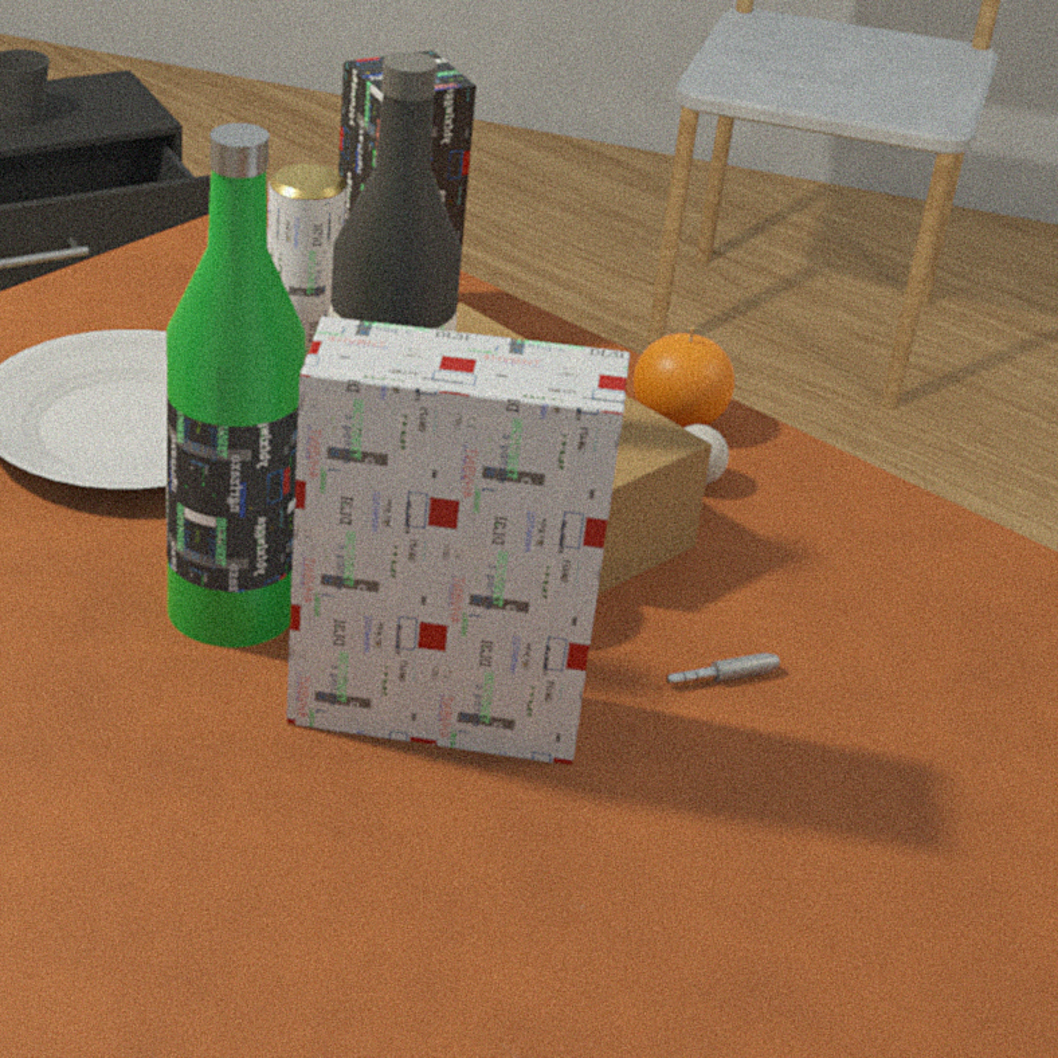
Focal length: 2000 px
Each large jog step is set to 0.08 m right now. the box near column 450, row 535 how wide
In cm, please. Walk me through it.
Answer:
Distance from the camera ~ 101.7 cm
Endpoints: (295, 522), (601, 558)
Size in pixels = sqrt((601 - 295)**2 + (558 - 522)**2) = 308 px
Actual size = distance from the camera * size in pixels / focal length = 101.7 * 308 / 2000 = 15.7 cm
